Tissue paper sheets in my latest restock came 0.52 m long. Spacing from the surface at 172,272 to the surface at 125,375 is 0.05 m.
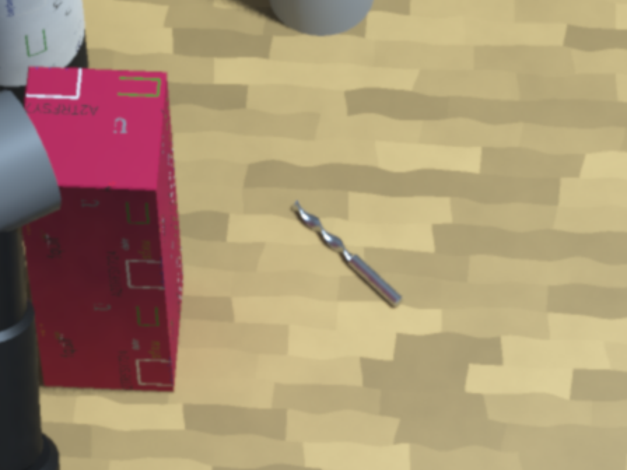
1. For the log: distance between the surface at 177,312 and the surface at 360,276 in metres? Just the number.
0.08
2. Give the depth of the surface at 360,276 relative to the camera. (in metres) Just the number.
1.58
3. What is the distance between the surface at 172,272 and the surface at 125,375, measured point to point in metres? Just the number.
0.05
